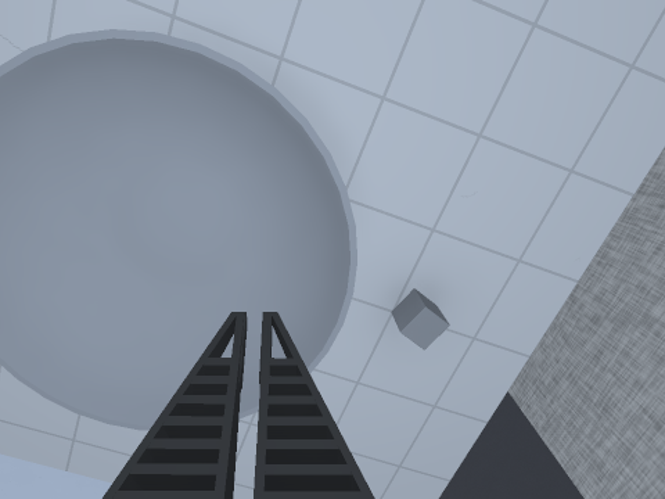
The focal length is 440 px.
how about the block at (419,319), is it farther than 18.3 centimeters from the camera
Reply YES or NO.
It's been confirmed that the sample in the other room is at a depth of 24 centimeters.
YES.
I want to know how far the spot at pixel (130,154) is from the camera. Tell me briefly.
Depth: 22 centimeters.
